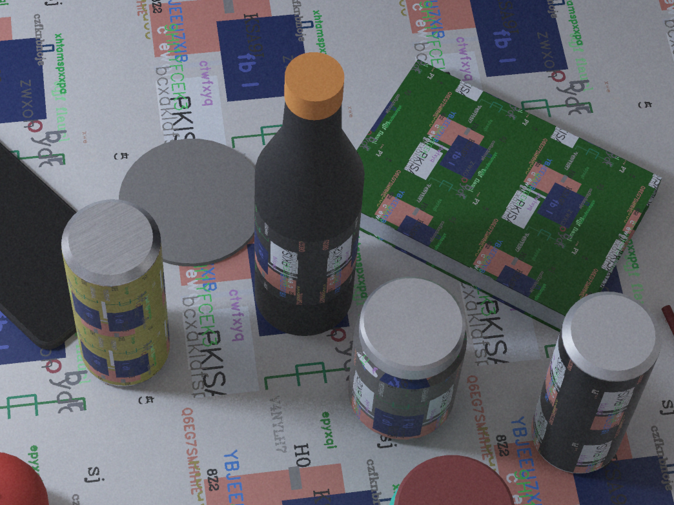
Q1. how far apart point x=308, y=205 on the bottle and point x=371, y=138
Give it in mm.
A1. approx. 181 mm

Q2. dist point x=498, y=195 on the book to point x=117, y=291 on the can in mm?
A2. approx. 272 mm

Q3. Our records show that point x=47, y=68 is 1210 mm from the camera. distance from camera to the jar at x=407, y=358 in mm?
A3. approx. 1012 mm

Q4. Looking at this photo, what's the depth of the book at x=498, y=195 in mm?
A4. approx. 1150 mm

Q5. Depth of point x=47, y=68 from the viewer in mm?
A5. 1210 mm

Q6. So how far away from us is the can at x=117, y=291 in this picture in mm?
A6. approx. 994 mm

